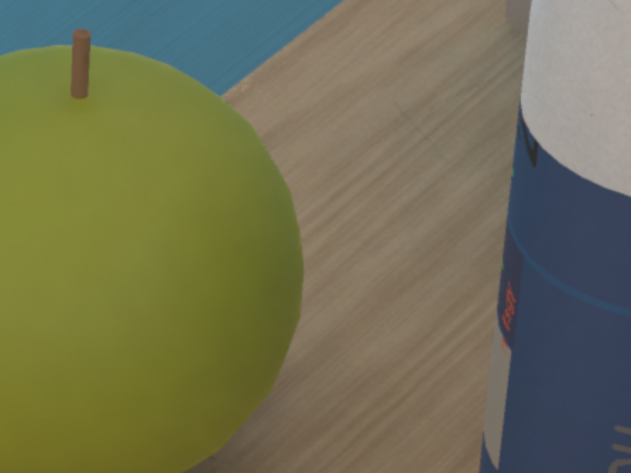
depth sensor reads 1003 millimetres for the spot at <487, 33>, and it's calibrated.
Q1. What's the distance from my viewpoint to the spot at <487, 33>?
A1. 1003 millimetres

